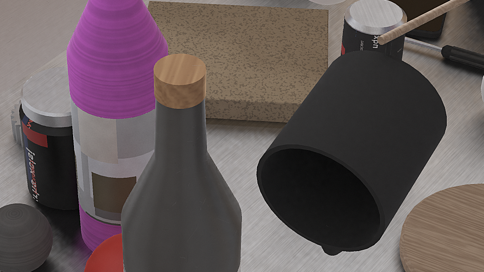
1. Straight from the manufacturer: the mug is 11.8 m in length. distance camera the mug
65.2 centimetres
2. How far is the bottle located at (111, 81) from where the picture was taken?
86 centimetres
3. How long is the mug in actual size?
That 11.8 m doesn't fit this picture. I'd estimate 11.8 centimetres.
